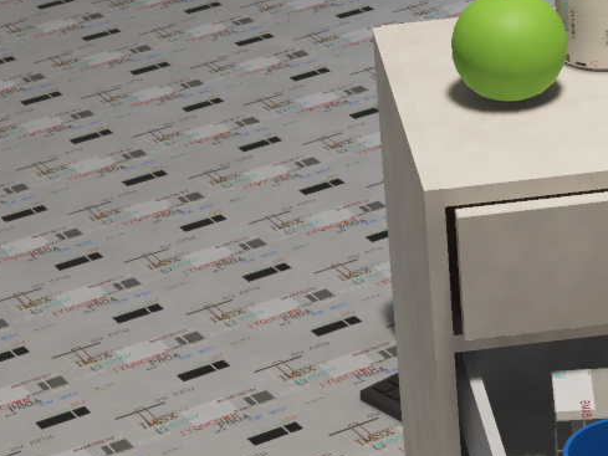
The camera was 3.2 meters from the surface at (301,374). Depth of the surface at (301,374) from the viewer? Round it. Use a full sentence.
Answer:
The surface at (301,374) has a depth from the camera of 3.2 meters.
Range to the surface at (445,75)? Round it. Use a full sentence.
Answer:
Along the camera's viewing axis, the surface at (445,75) is 2.2 meters out.
